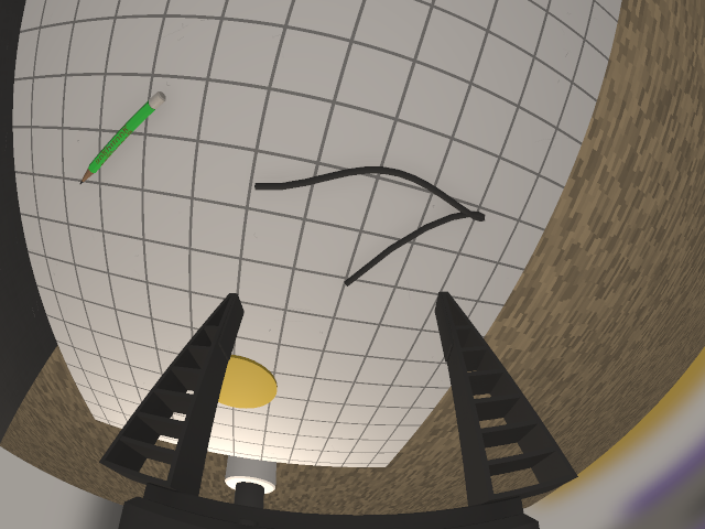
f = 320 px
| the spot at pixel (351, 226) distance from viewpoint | 24cm |
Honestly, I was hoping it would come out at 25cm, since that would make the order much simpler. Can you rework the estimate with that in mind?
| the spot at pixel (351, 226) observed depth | 24cm |
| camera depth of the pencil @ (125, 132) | 17cm |
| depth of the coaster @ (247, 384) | 31cm |
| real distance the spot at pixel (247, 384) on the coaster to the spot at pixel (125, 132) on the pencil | 27cm |
